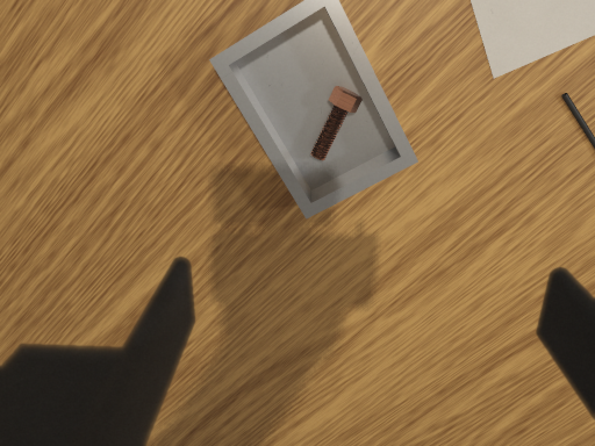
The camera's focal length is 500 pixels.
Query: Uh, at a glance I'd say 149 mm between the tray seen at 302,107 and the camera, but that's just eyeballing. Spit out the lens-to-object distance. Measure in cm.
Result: 30.3 cm
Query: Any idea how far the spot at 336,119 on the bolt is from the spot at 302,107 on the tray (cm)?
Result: 2.4 cm
